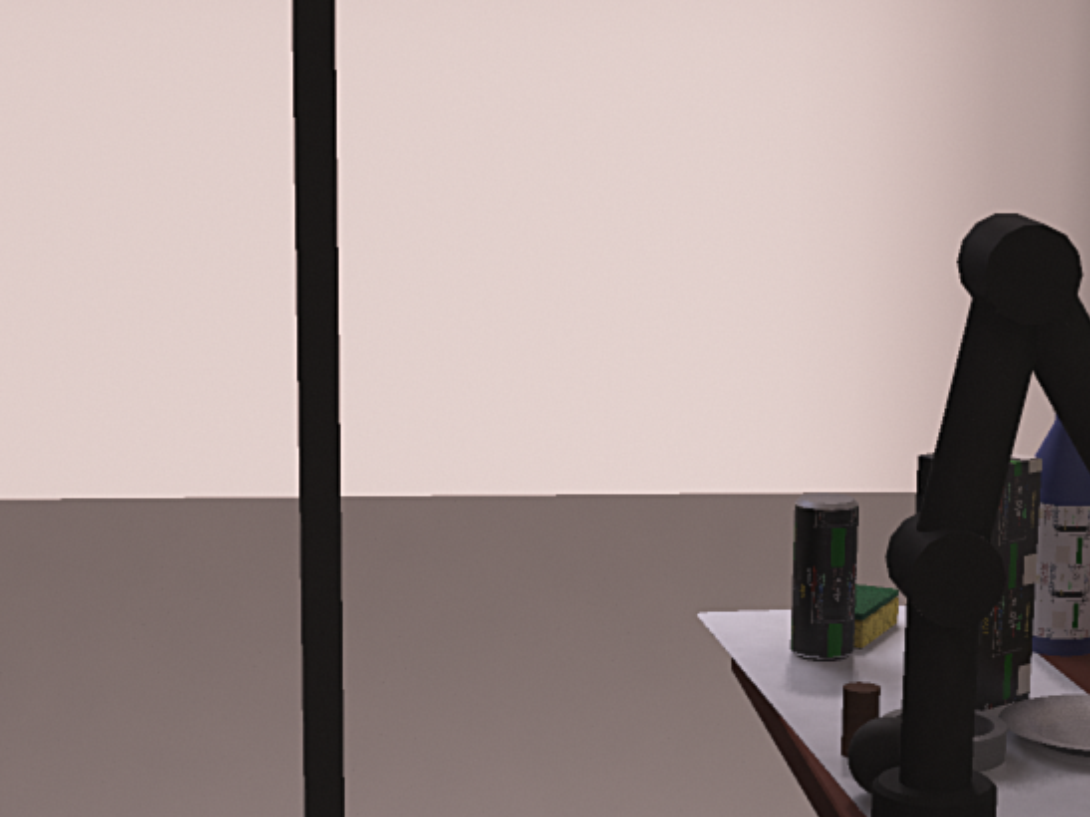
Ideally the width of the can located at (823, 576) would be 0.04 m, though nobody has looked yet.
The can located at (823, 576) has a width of 0.05 m.
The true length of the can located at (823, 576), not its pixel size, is 0.14 m.
